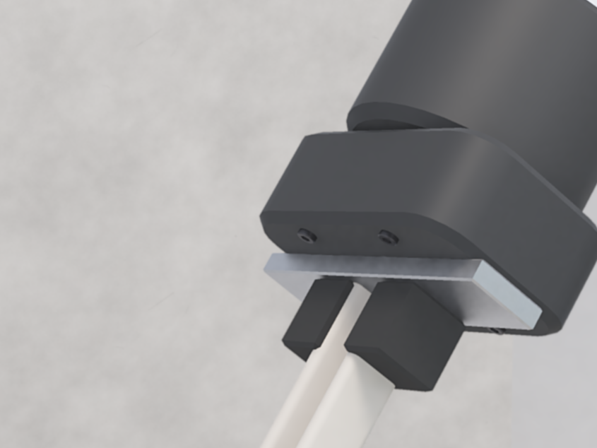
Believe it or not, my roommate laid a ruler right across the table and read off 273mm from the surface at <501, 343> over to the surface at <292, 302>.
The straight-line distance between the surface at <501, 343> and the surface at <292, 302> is 273mm.
